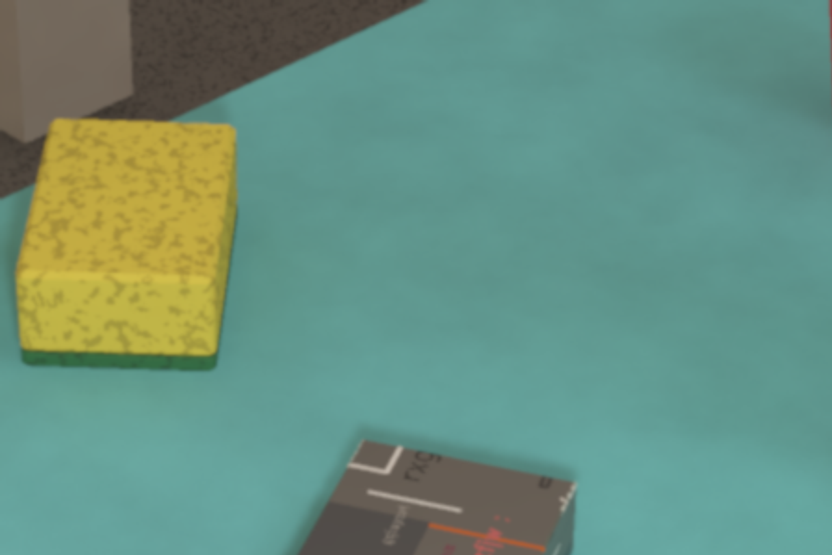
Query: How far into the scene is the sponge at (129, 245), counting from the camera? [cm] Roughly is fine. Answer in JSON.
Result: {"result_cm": 119}
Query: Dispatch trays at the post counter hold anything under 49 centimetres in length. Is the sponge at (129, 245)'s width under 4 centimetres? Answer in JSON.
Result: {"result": false}
